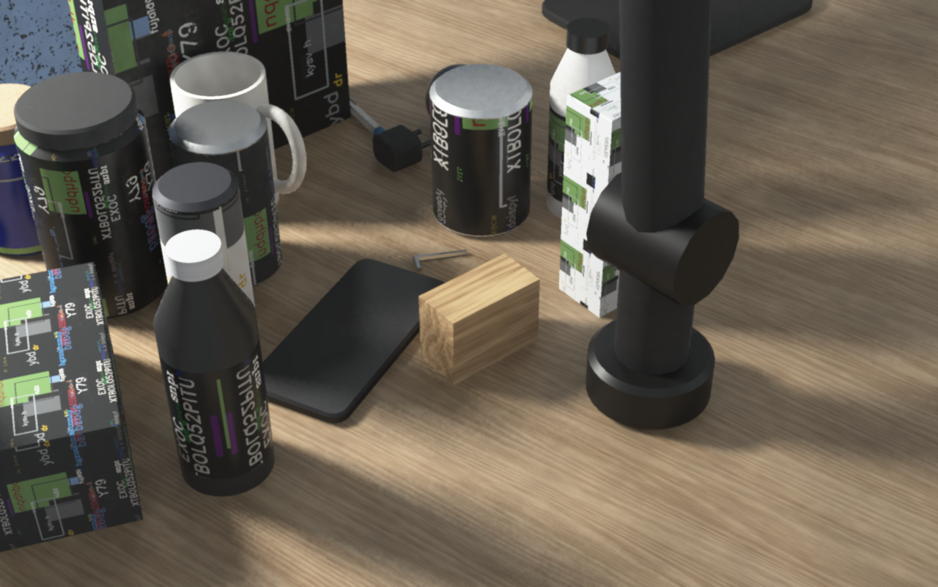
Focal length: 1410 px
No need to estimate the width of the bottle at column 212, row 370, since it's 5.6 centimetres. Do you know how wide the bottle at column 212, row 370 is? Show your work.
True size ≈ 5.6 cm, as given
No estimate is needed, so the answer is 5.6 cm.
